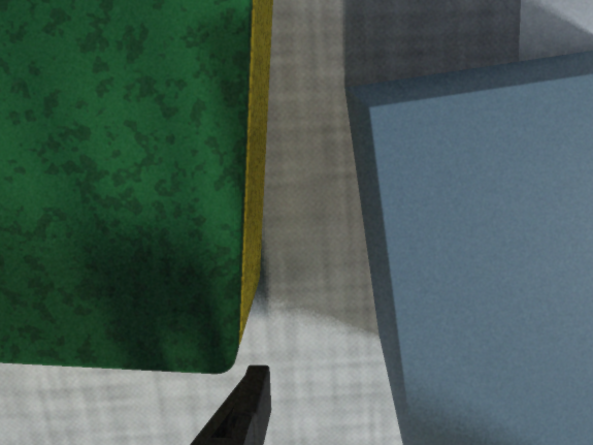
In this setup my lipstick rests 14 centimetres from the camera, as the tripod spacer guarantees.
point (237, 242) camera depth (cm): 8.8
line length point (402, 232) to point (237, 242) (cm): 3.5
